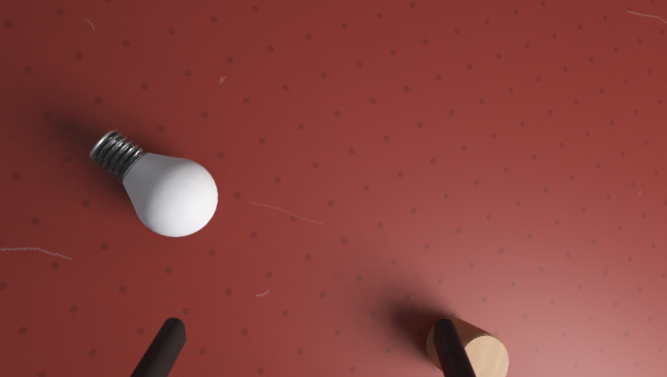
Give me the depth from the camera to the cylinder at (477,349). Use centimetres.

21.1 cm

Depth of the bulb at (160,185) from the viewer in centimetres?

17.4 cm

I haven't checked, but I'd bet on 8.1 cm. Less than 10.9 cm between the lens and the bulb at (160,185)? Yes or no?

No

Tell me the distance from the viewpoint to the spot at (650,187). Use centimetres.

28.4 cm

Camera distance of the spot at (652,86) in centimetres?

28.7 cm

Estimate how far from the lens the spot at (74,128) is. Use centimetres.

19.7 cm

